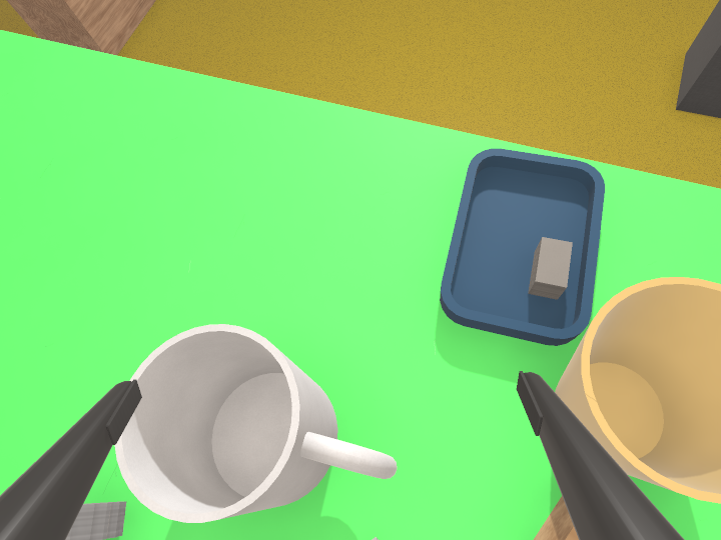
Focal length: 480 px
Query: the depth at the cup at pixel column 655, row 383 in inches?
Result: 9.9 inches
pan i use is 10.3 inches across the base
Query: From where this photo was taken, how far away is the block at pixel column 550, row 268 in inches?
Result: 10.6 inches
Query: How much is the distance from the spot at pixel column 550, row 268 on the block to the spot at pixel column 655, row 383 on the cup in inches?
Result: 3.1 inches
